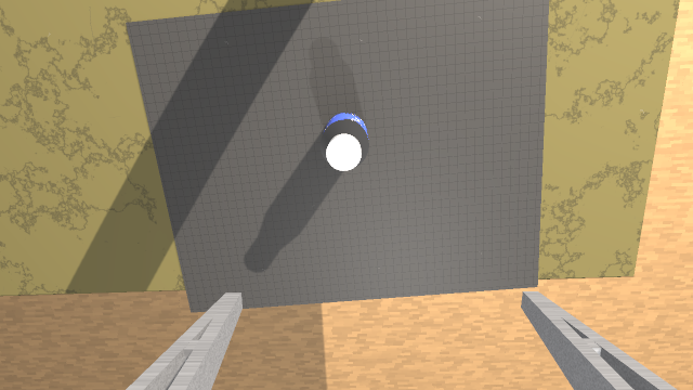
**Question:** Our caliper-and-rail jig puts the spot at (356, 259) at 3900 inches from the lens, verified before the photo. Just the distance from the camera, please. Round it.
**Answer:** About 21 inches, going by the photo. Is 3900 inches a typo?

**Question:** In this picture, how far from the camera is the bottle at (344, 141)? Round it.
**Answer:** 14 inches

